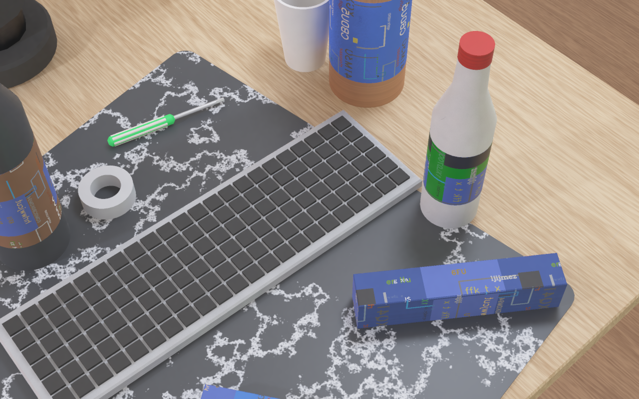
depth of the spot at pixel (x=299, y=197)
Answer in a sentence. Along the camera's viewing axis, the spot at pixel (x=299, y=197) is 961mm out.
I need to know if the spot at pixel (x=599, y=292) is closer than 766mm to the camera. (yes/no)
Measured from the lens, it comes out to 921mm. No.
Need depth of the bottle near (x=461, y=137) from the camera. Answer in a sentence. In camera coordinates, the bottle near (x=461, y=137) has a depth of 853mm.
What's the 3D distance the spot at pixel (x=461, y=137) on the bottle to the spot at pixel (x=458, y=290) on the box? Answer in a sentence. In the real scene, the spot at pixel (x=461, y=137) on the bottle and the spot at pixel (x=458, y=290) on the box are separated by 143mm, point to point.
